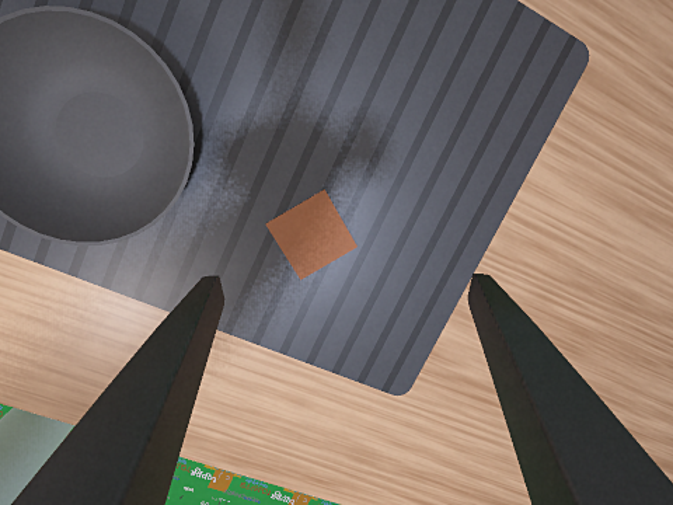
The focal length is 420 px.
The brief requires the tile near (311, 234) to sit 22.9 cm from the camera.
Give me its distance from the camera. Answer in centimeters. about 39.9 cm
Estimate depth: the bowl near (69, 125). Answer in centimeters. about 35.3 cm
